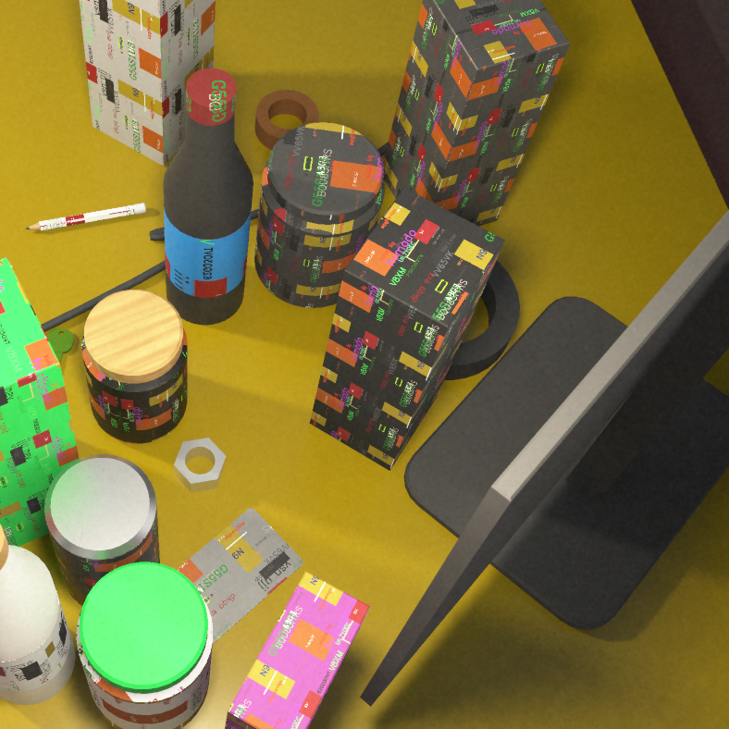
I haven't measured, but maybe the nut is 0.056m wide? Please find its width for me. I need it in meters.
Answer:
Looks like 0.036m.
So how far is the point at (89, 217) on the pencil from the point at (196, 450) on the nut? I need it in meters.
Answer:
Roughly 0.218m.
